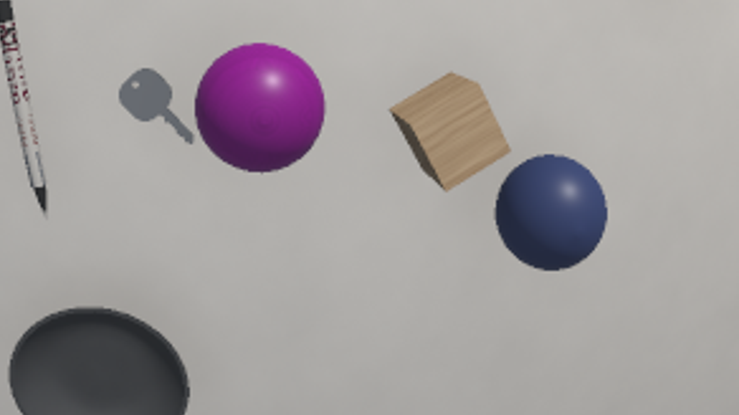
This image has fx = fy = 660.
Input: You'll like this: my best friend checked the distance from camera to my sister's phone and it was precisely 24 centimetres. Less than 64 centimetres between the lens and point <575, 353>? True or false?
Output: True
